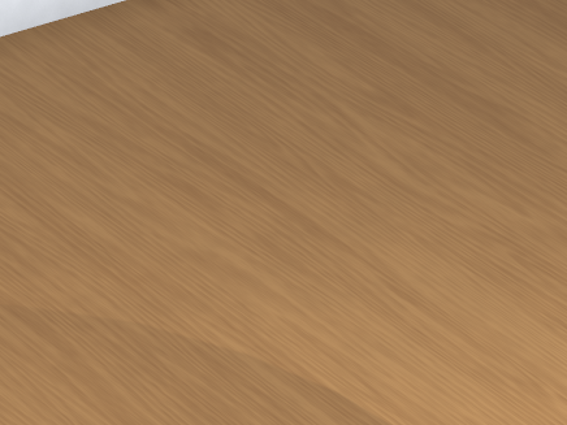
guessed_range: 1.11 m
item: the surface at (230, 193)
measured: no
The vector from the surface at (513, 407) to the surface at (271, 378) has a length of 0.18 m.
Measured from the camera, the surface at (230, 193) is 3.09 m away.
